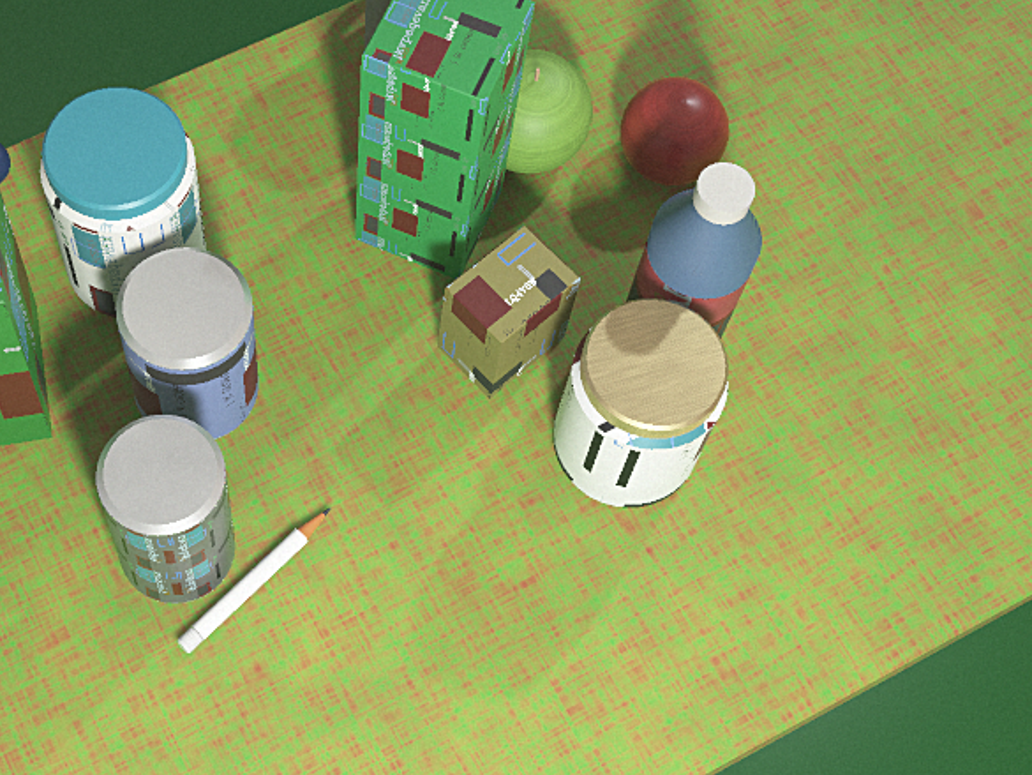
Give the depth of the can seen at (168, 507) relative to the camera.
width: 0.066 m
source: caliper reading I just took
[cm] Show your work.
Physical size = 6.6 cm (given)
Endpoints: (108, 524), (228, 494)
Apparent size = sqrt((228 - 108)^2 + (524 - 494)^2) = 124 px
Focal length ≈ 1780 px
Depth = focal length * physical size / apparent size = 1780 * 6.6 / 124 = 94.7 cm
